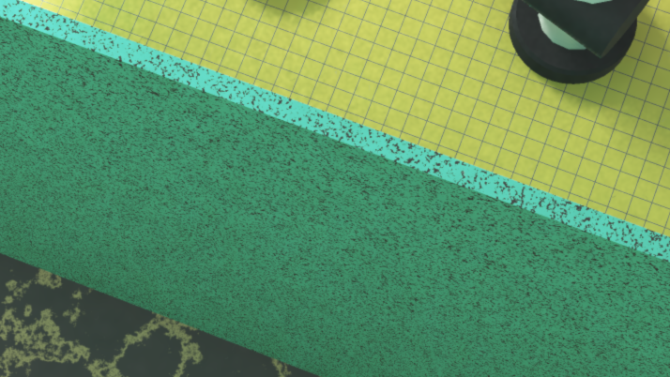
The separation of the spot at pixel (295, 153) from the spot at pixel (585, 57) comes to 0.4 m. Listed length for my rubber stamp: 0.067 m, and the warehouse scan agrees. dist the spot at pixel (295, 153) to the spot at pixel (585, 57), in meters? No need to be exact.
0.4 m.

